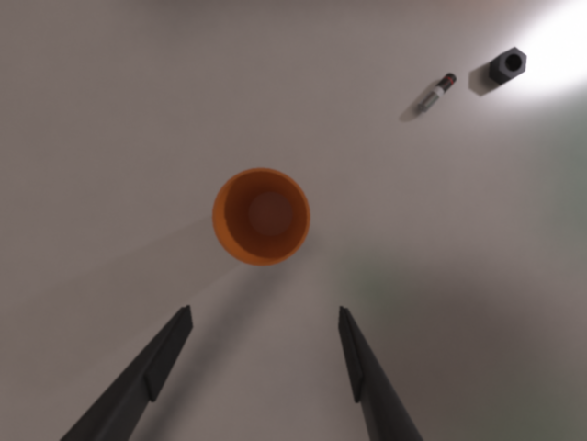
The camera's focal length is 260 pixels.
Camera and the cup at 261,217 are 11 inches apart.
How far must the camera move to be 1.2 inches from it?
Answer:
9.8 inches.
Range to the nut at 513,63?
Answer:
10.6 inches.
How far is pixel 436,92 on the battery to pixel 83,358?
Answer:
18.7 inches.
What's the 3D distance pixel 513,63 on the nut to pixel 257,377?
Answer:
17 inches.
